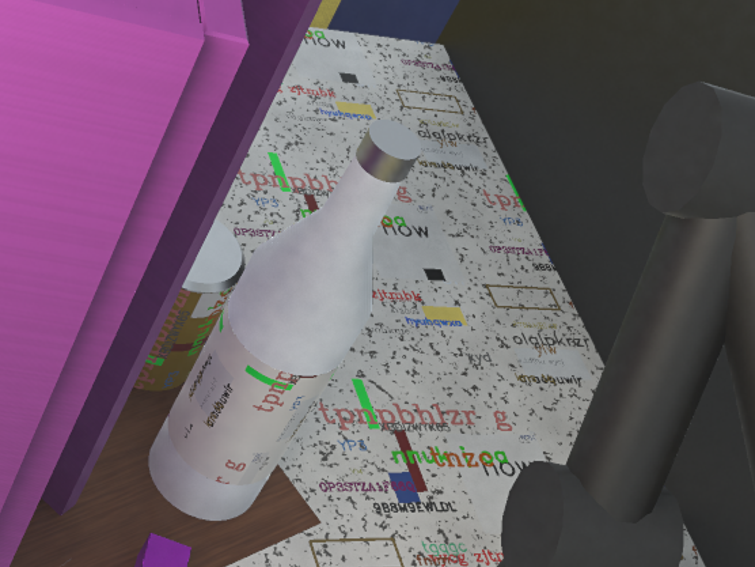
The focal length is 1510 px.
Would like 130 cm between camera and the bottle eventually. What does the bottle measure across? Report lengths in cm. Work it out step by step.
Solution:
Depth ~ 85.9 cm
Opposite edges: (235, 287), (350, 348)
Size in the image = sqrt((350 - 235)**2 + (348 - 287)**2) = 130 px
Real size = depth * size in the image / focal length = 85.9 * 130 / 1510 = 7.4 cm
